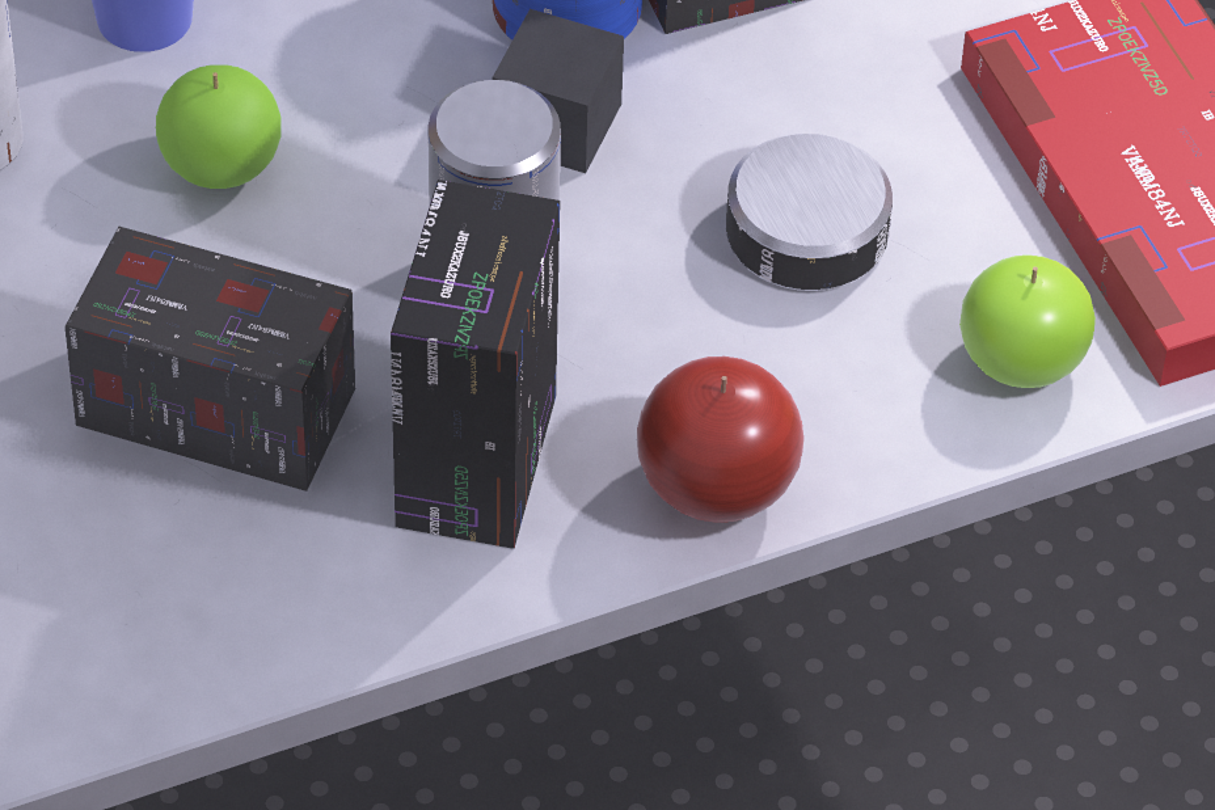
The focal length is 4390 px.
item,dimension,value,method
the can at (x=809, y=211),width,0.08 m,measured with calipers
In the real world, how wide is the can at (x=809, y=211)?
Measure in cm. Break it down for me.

Real span = 8.0 cm (your figure)
There's nothing to calculate: the width is 8.0 cm.
